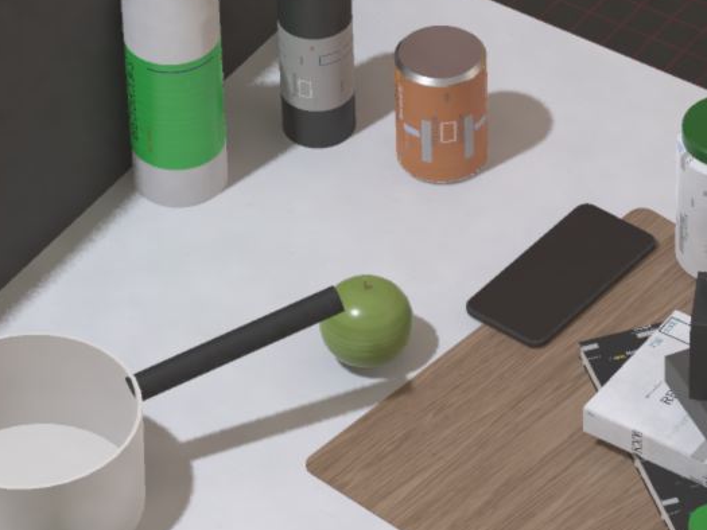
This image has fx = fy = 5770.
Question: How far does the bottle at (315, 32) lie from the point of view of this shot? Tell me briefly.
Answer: That's 4.58 m.

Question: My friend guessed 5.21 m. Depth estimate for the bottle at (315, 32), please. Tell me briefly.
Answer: 4.58 m, roughly.

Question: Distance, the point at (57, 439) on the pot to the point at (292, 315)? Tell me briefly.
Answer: approx 0.22 m

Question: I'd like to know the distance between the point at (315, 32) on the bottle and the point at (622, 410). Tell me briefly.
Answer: It's about 0.43 m.

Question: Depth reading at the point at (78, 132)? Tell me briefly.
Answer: The depth is 4.56 m.

